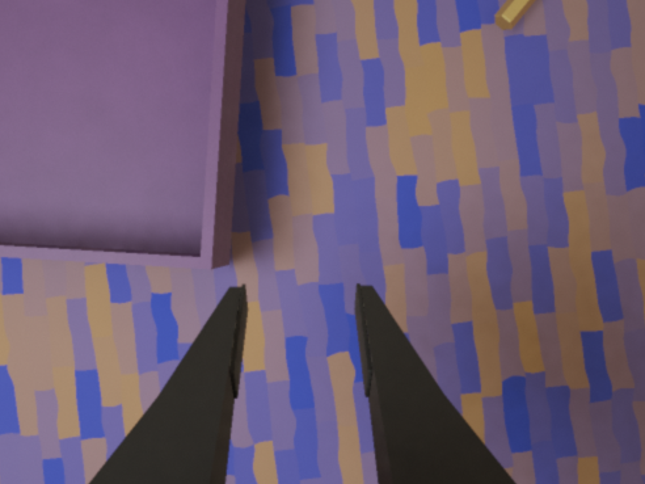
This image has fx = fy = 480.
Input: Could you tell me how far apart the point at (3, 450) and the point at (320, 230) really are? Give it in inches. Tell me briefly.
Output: The 3D distance between the point at (3, 450) and the point at (320, 230) comes to 5.9 inches.
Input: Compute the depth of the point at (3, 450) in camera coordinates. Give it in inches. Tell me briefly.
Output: The camera sees the point at (3, 450) at a depth of 7.2 inches.
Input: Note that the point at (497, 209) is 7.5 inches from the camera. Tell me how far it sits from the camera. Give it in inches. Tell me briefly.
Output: The distance from the camera to the point at (497, 209) is 7.5 inches.
